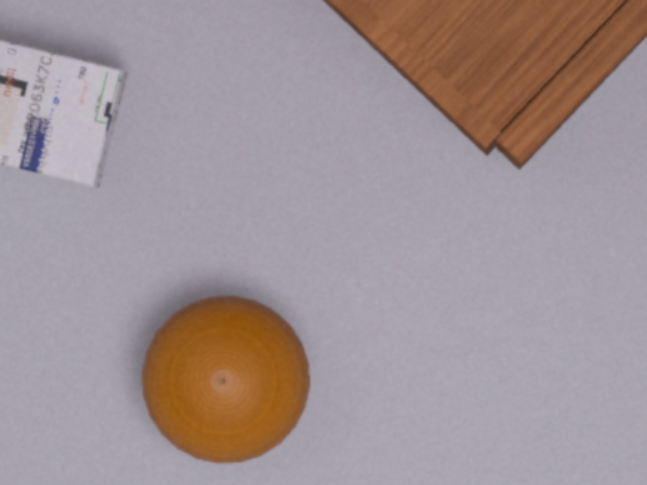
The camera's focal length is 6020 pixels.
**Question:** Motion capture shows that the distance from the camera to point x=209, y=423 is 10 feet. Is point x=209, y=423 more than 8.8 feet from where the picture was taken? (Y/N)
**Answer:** Y

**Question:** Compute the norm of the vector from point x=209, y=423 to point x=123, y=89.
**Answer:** 0.6 feet

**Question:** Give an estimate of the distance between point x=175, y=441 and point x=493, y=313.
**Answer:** Straight line: 0.6 feet.

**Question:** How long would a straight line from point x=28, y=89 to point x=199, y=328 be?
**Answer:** 0.5 feet

